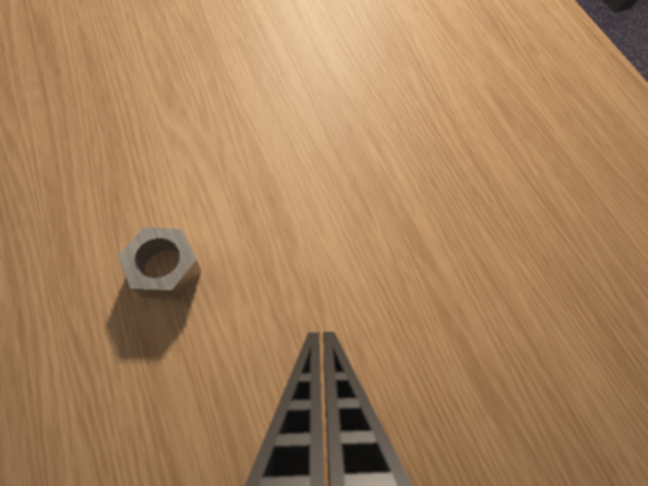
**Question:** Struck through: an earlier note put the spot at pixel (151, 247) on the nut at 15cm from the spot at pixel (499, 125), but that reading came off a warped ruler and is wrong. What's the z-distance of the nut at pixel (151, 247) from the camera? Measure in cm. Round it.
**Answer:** around 15cm

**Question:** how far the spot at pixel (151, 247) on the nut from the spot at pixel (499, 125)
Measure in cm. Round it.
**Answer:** around 20cm

